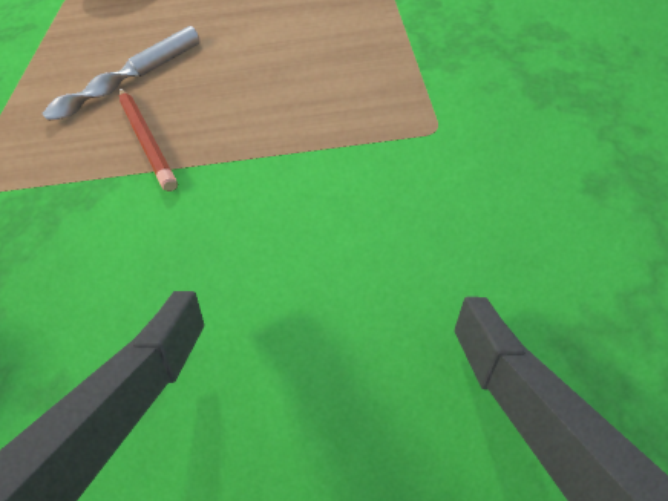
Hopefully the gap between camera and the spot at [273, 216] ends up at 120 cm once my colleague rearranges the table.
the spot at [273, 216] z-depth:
16.2 cm.
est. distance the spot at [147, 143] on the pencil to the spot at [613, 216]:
25.3 cm.
